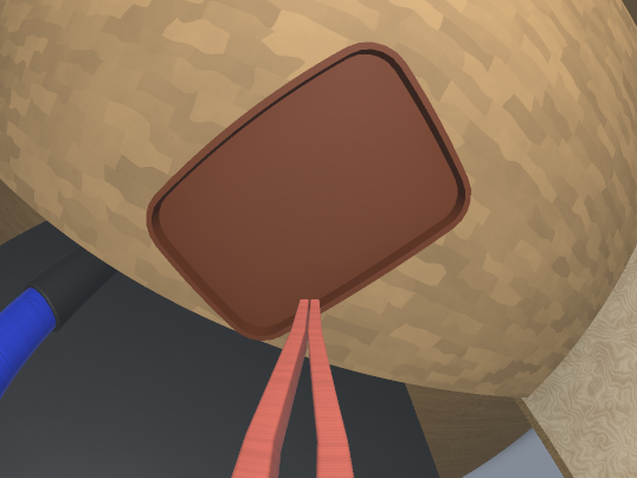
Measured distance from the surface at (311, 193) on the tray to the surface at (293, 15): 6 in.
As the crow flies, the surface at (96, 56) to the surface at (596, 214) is 25 in.
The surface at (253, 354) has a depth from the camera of 26 in.
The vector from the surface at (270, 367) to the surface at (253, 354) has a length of 2 in.
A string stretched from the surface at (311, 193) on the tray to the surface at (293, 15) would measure 6 in.
